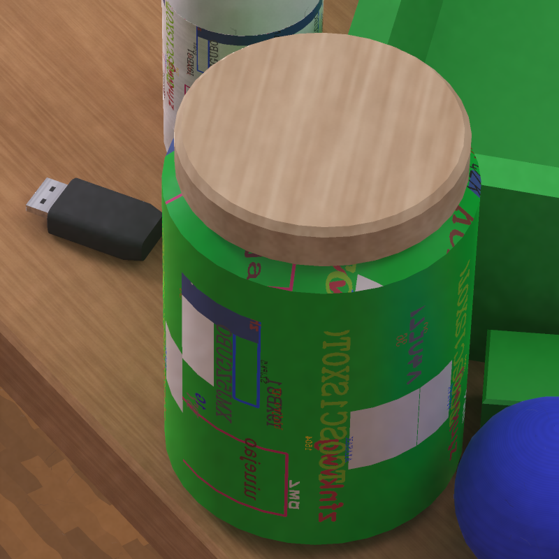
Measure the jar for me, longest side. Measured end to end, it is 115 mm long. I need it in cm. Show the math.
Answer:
True span = 11.5 cm (as stated)
There's nothing to calculate: the length is 11.5 cm.
